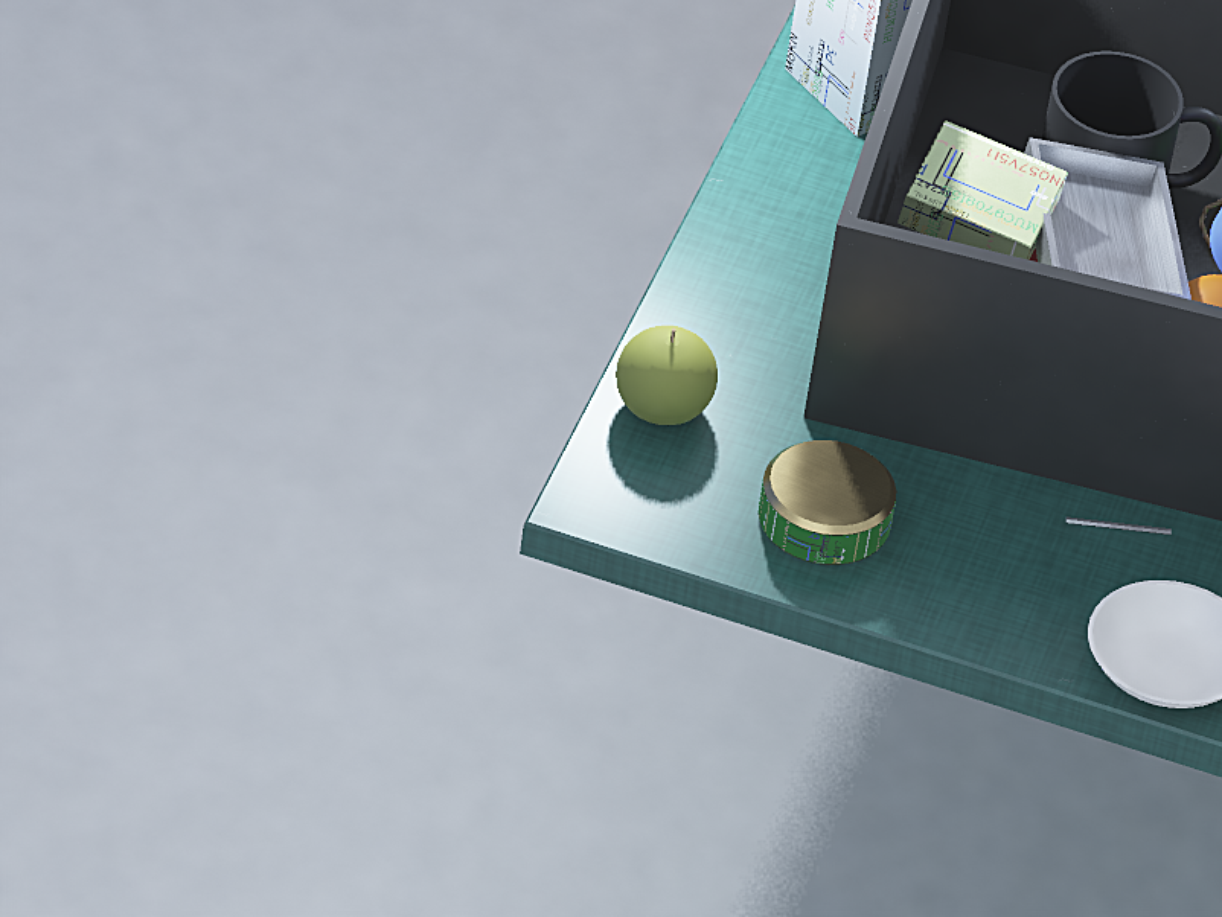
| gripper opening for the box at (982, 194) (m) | 0.09 |
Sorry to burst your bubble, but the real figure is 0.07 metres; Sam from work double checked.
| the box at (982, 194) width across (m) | 0.07 |
